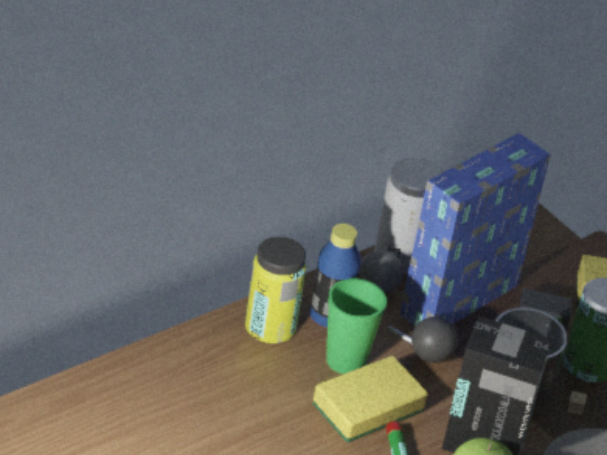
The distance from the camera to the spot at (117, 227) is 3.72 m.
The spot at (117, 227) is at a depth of 3.72 m.
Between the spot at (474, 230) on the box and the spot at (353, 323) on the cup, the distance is 0.19 m.
